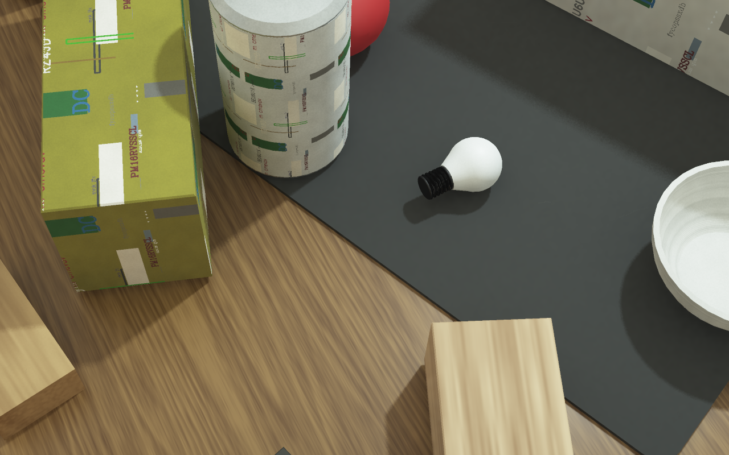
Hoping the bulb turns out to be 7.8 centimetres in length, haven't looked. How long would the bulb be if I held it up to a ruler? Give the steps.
Depth ≈ 54.7 cm
Opposite edges: (426, 172), (501, 160)
Apparent size = √((501 - 426)² + (172 - 160)²) = 76 px
Focal length ≈ 1050 px
True size = depth × apparent size / focal length = 54.7 × 76 / 1050 = 4.0 cm
